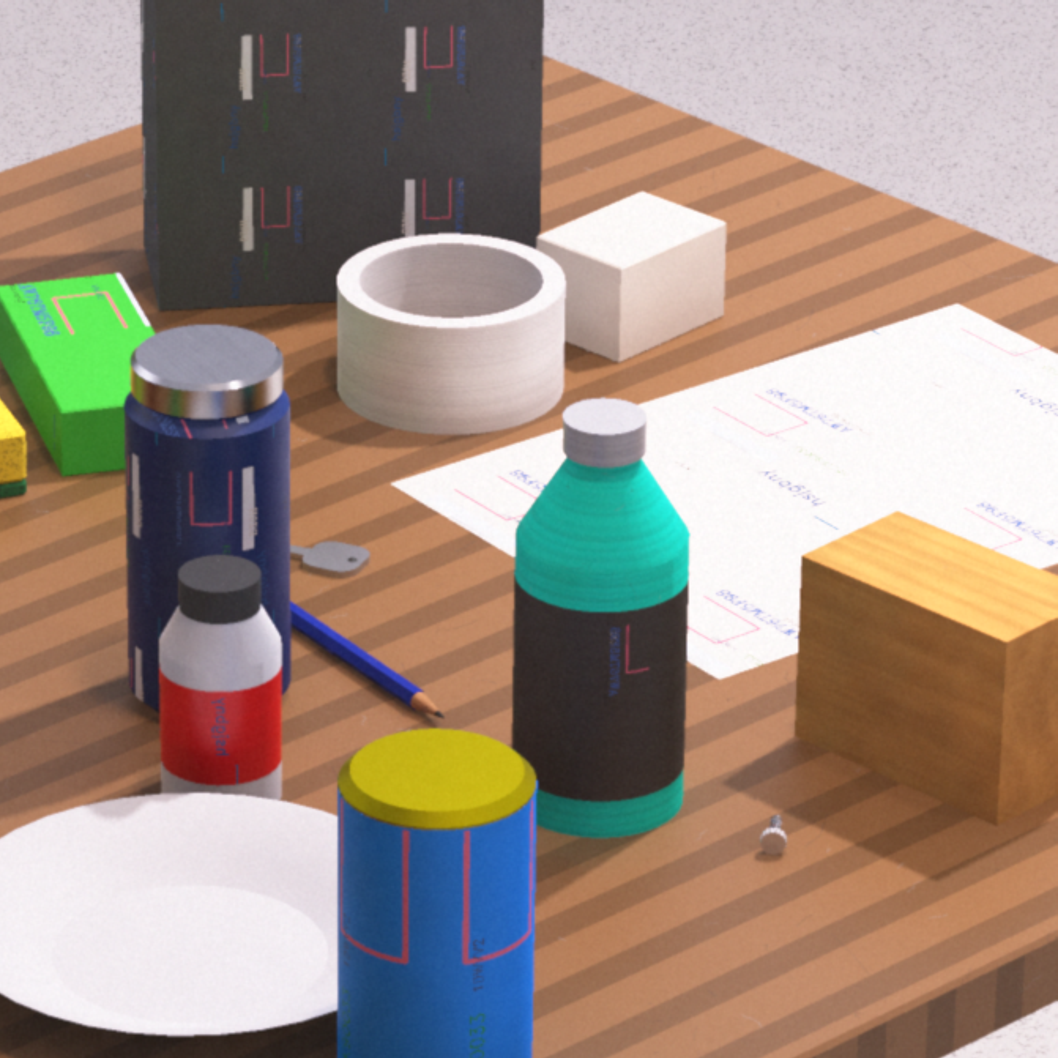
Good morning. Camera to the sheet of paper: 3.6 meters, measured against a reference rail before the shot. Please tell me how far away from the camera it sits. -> 3.6 meters
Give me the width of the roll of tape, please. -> ~0.12 meters
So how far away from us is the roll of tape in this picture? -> ~3.62 meters
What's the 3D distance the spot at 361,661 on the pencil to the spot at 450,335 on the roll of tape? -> ~0.29 meters
